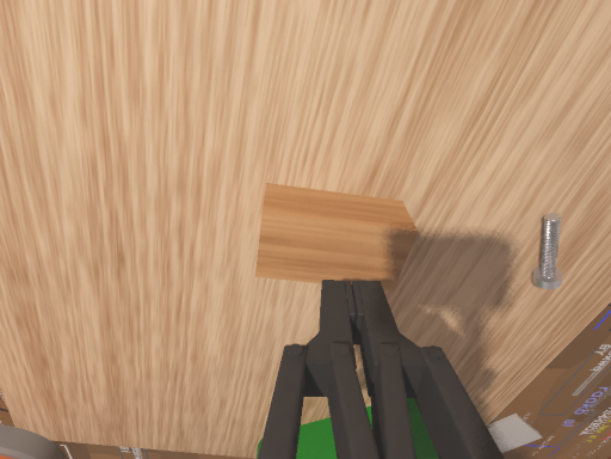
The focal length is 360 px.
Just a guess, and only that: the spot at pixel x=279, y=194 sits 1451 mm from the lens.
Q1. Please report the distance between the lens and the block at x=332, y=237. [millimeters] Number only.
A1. 176

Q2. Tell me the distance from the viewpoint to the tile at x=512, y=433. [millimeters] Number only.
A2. 342

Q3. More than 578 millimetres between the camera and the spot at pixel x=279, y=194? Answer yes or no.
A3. No

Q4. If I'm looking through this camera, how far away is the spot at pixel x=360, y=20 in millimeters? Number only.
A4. 151

